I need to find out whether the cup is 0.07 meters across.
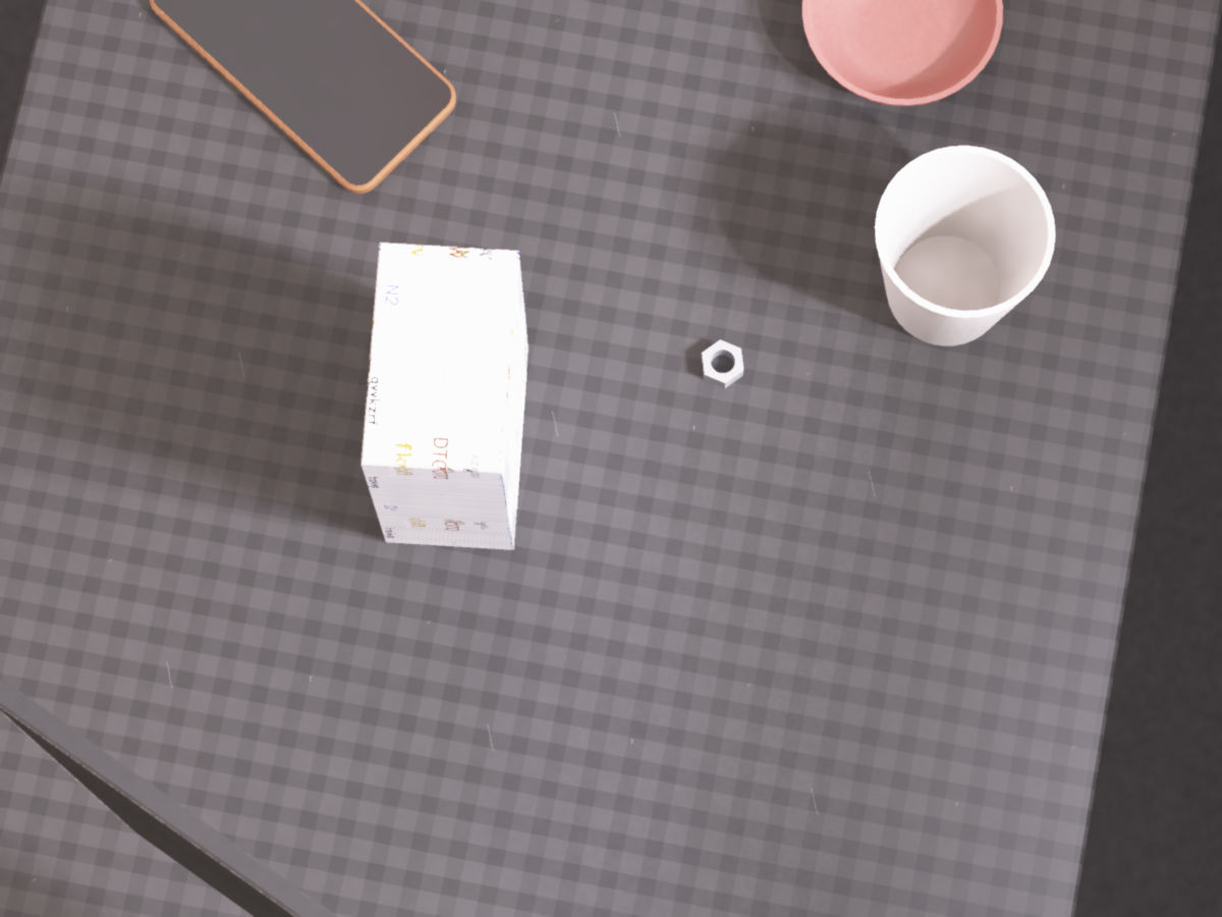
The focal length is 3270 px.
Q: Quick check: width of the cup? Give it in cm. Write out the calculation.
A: Distance ≈ 156.1 cm
Edge pixels: (888, 300), (1028, 174)
Span in the image = √((1028 - 888)² + (300 - 174)²) = 188 px
Actual span = distance · span in the image / focal length = 156.1 · 188 / 3270 = 9.0 cm
